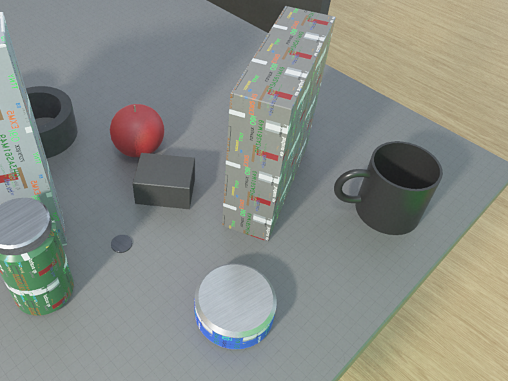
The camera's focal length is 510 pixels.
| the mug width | 11 centimetres |
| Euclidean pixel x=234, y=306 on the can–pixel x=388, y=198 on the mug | 22 centimetres |
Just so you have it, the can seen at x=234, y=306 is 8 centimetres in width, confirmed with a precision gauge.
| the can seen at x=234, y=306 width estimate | 8 centimetres |
